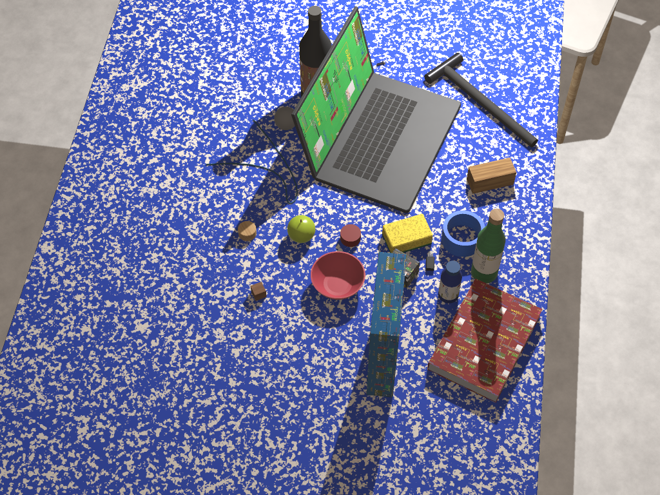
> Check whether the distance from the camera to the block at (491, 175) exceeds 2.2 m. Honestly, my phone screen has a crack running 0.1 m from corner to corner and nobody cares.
Yes.
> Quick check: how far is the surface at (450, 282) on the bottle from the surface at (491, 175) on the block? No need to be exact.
About 0.3 m.
